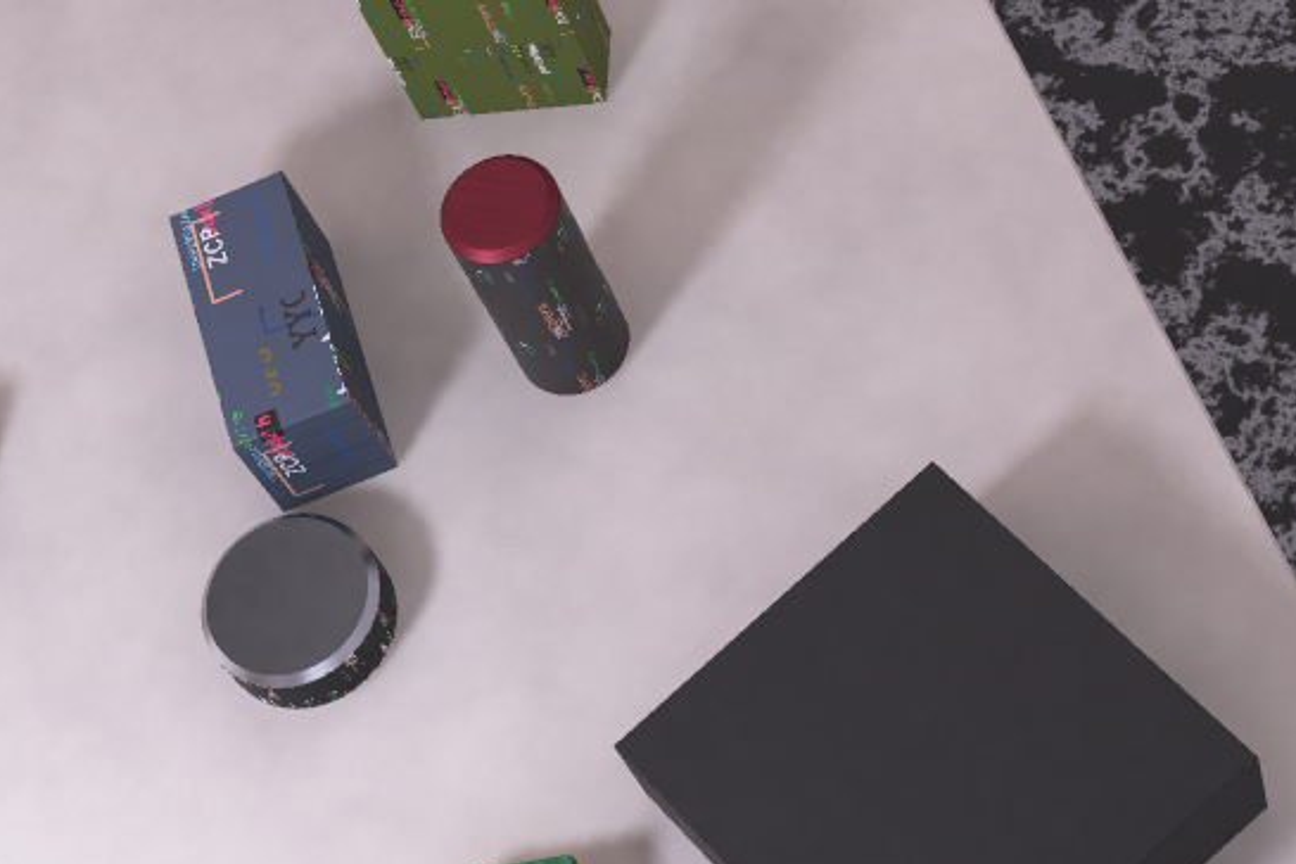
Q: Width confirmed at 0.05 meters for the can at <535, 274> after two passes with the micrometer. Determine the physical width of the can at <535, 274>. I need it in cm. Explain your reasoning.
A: Physical size = 5.0 cm (as stated)
No estimate is needed, so the answer is 5.0 cm.
